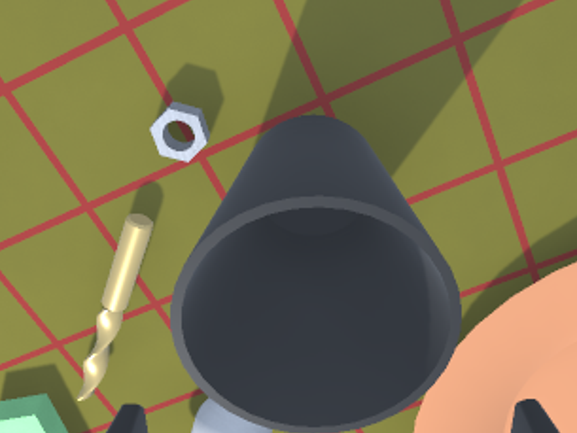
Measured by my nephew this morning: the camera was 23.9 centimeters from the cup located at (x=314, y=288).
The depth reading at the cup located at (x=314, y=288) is 23.9 centimeters.
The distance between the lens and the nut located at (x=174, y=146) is 25.1 centimeters.
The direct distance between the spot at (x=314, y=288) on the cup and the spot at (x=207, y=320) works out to 6.1 centimeters.
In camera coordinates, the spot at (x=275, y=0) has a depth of 23.2 centimeters.
